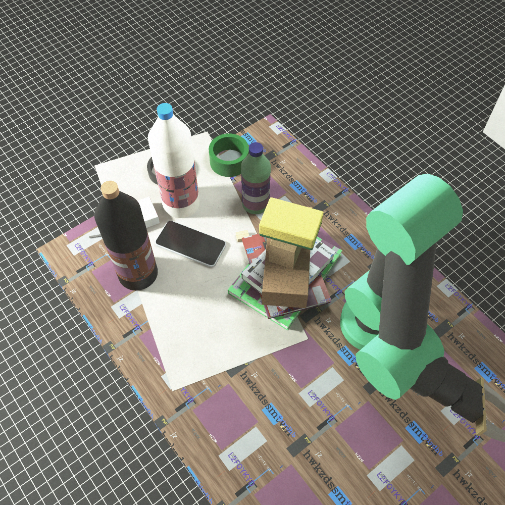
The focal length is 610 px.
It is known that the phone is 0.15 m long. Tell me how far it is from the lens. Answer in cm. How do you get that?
True size = 15.0 cm (your figure)
Edges: (161, 232), (220, 255)
Apparent size = sqrt((220 - 161)**2 + (255 - 232)**2) = 63 px
Depth = focal length * true size / apparent size = 610 * 15.0 / 63 = 145.2 cm
